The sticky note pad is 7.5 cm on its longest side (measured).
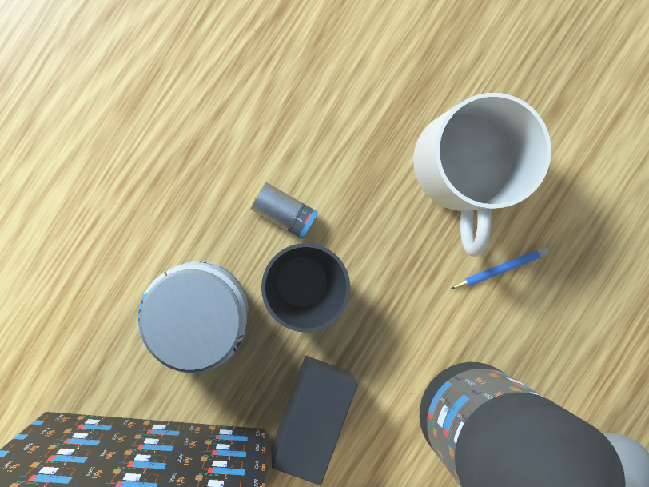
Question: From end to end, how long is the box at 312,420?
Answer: 9 cm

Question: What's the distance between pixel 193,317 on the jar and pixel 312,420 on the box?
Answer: 12.5 cm

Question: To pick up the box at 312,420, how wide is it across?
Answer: 4.6 cm

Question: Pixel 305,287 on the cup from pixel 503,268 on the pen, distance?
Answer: 16.4 cm

